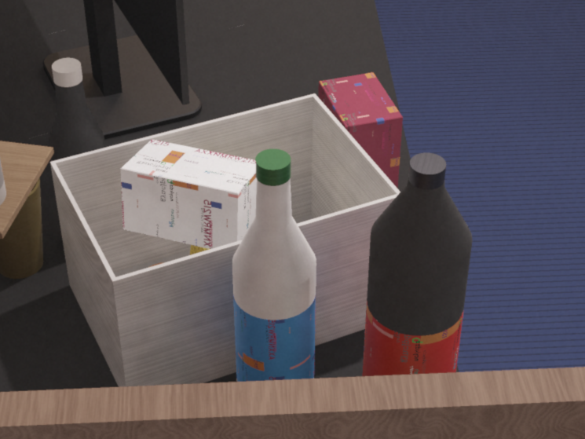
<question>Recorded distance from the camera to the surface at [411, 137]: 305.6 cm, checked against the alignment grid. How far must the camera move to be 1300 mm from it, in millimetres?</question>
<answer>1756 mm</answer>
